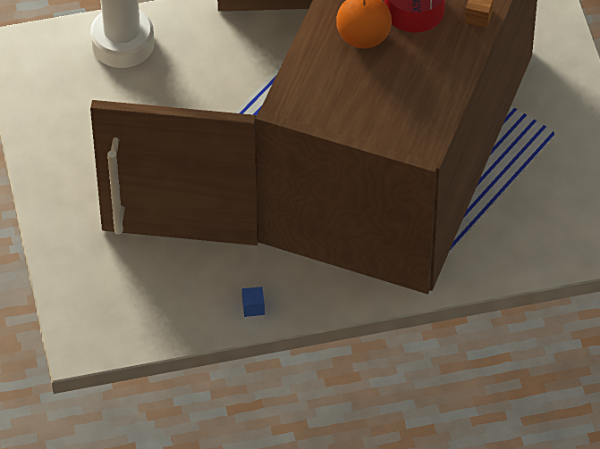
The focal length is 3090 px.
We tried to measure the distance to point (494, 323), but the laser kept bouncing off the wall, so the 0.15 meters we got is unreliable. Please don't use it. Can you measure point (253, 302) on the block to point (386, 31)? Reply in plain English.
0.39 meters
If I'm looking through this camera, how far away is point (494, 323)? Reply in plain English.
4.91 meters from the camera.
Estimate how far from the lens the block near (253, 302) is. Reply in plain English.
Roughly 3.91 meters.
